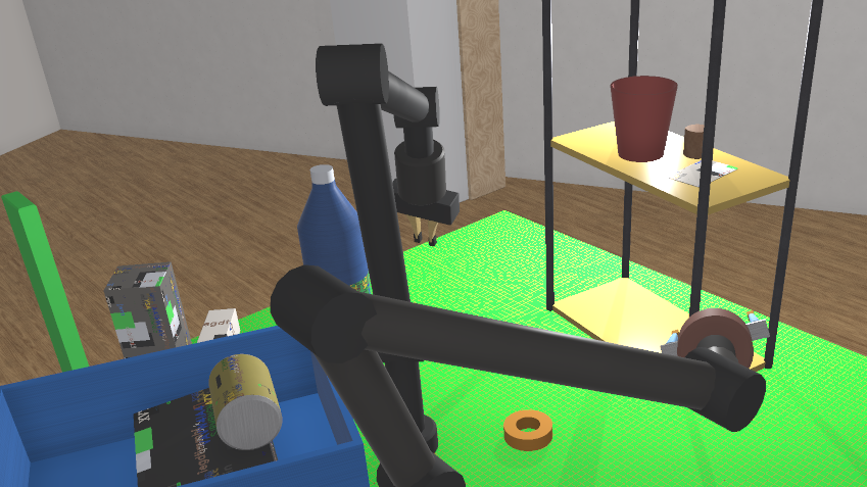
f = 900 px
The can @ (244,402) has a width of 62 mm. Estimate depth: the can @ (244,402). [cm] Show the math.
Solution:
Actual size = 6.2 cm (your figure)
Edge pixels: (212, 408), (275, 395)
Size in the image = sqrt((275 - 212)^2 + (408 - 395)^2) = 64 px
Depth = focal length * actual size / size in the image = 900 * 6.2 / 64 = 87.2 cm
